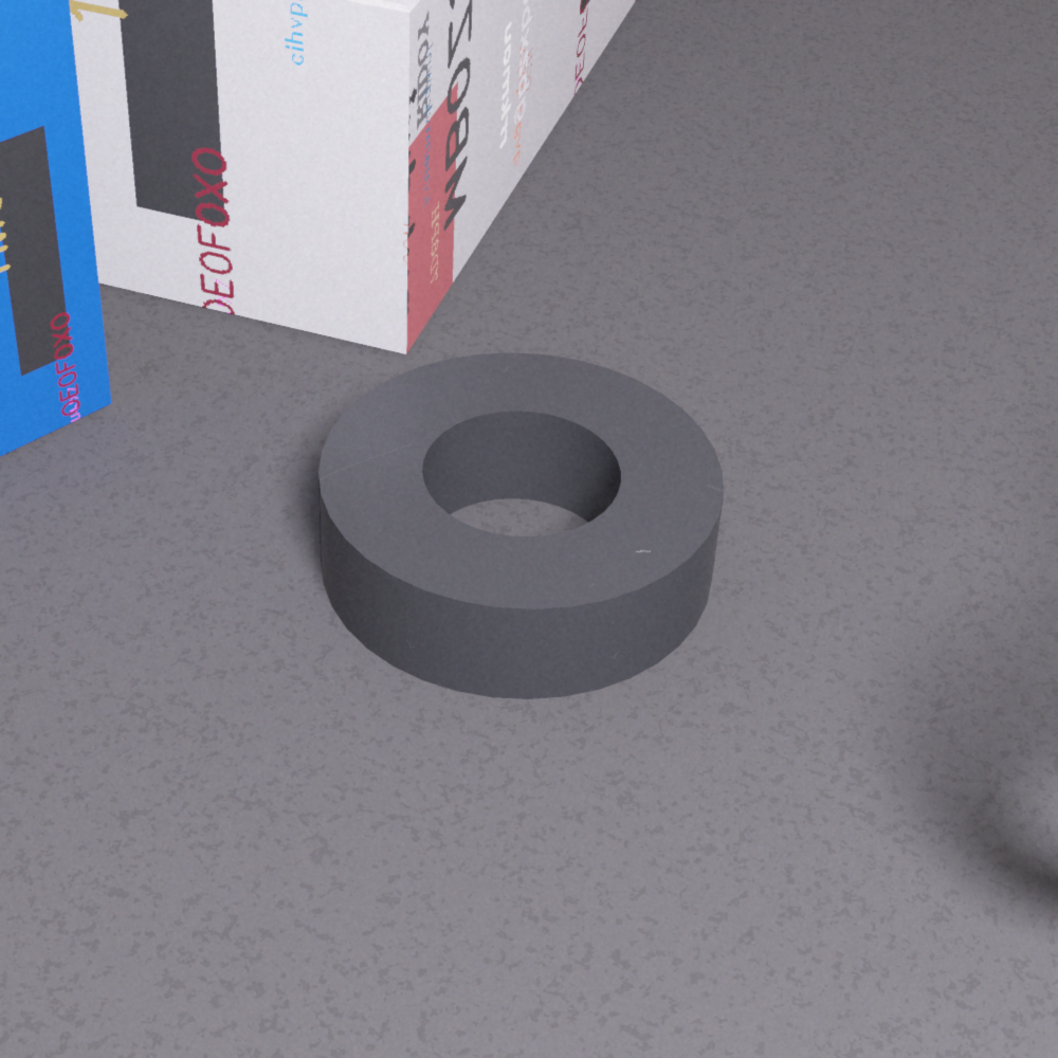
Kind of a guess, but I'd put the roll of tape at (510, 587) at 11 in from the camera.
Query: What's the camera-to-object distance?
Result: Approx. 12.3 in
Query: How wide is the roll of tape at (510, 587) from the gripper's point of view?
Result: Approx. 2.5 in
